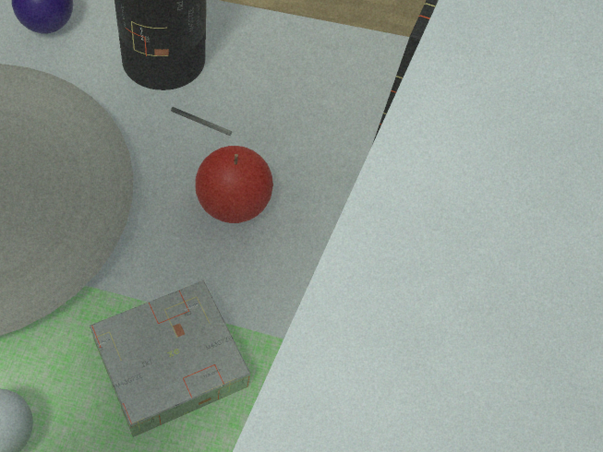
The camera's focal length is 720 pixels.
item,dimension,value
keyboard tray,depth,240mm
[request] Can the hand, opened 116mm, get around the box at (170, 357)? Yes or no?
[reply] Yes.
